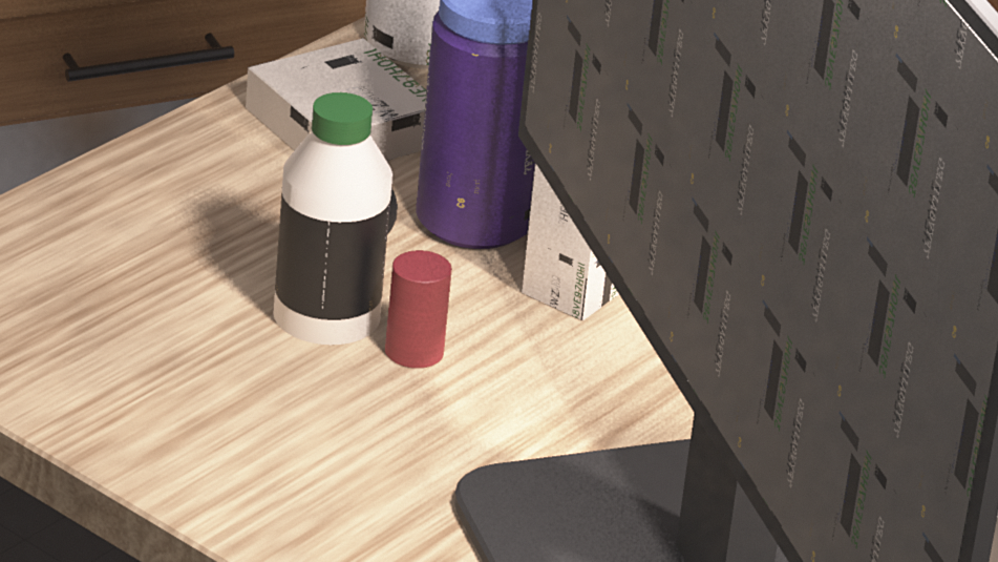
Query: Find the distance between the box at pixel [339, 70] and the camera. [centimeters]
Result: 214 cm
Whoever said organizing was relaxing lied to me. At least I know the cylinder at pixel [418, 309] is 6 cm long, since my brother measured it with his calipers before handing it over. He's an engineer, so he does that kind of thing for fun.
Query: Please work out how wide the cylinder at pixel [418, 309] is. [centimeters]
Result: 3 cm
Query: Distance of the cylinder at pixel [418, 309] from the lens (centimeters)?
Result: 193 cm
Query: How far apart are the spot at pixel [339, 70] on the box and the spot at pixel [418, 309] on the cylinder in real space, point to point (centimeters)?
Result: 26 cm
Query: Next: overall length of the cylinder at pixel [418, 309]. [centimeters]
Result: 6 cm
